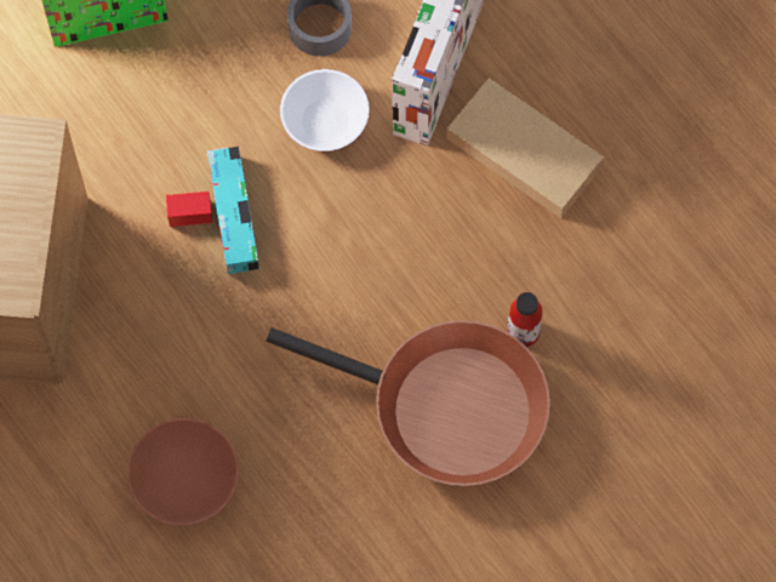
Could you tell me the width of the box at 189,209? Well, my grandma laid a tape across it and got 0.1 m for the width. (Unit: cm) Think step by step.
True span ≈ 10.0 cm, as given
There's nothing to calculate: the width is 10.0 cm.
